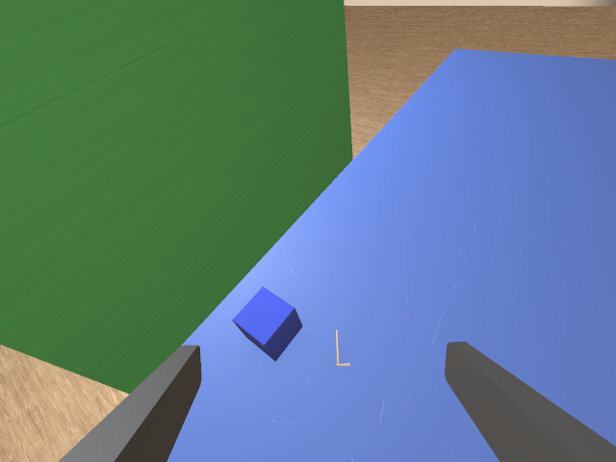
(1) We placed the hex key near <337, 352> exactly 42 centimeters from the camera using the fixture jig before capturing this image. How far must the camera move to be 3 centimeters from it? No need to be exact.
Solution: 39 centimeters
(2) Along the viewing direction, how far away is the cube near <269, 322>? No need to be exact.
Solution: 40 centimeters
